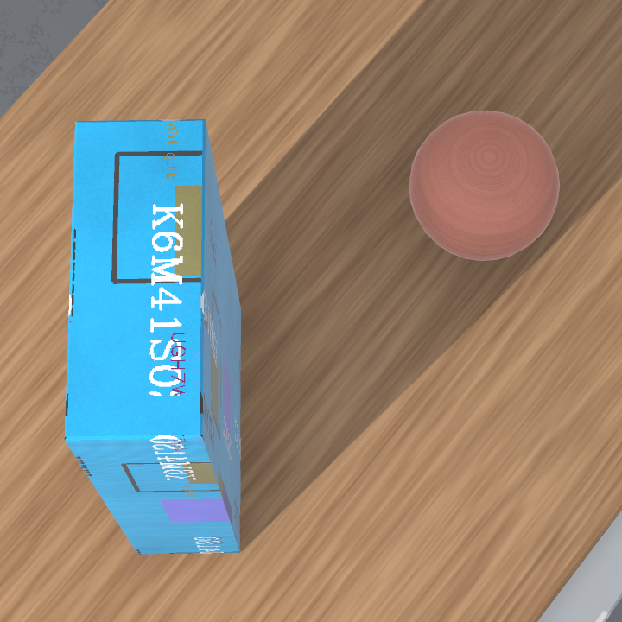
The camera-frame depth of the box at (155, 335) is 496 mm.
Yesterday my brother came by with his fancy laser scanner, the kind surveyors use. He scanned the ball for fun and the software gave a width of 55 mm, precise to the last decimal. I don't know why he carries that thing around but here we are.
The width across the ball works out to 55 mm.
